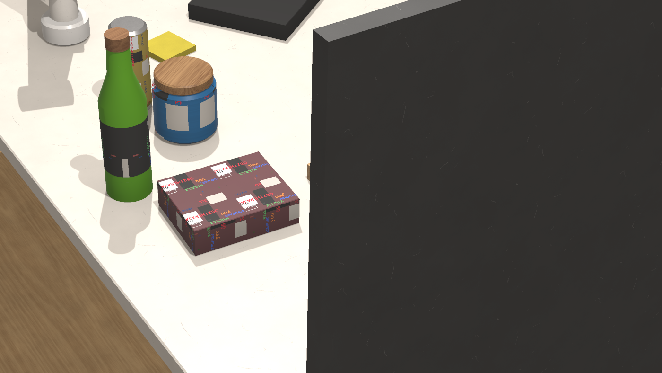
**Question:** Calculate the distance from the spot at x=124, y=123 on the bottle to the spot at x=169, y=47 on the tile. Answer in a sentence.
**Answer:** From the spot at x=124, y=123 on the bottle to the spot at x=169, y=47 on the tile it is 0.39 m.

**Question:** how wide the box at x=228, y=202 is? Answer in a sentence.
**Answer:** Width-wise, the box at x=228, y=202 comes in at 0.15 m.

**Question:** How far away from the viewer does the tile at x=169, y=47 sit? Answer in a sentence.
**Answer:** Relative to the camera, the tile at x=169, y=47 sits at a depth of 1.96 m.

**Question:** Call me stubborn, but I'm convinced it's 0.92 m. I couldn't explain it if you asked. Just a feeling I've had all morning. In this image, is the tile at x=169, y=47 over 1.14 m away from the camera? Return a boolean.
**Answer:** true

